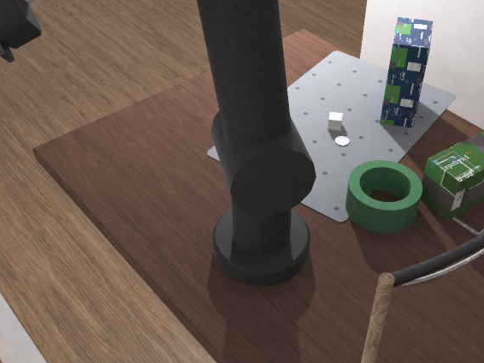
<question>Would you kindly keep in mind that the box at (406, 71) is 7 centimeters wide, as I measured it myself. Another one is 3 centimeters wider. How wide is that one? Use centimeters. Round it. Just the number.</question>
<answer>10</answer>
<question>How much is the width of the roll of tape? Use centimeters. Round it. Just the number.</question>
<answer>13</answer>
